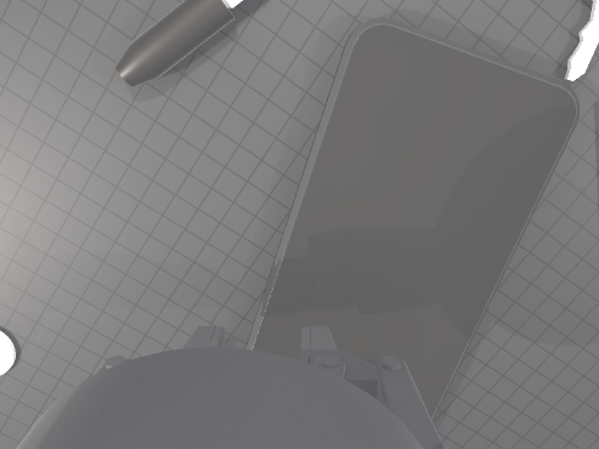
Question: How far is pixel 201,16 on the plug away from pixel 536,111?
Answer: 9.5 centimetres.

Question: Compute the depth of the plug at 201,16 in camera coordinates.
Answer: 13.1 centimetres.

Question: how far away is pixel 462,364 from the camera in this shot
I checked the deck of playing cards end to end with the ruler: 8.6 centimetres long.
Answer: 17.3 centimetres.

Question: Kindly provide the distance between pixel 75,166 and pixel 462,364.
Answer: 14.3 centimetres.

